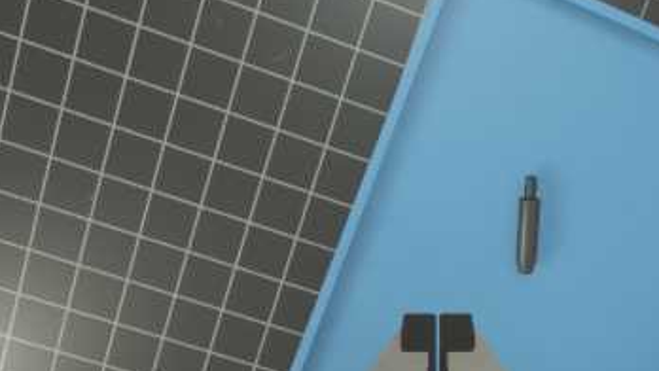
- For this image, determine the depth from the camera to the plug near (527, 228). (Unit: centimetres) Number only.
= 25.2
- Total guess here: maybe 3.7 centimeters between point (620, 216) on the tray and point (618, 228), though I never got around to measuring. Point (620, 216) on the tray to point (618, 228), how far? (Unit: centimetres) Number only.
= 0.6
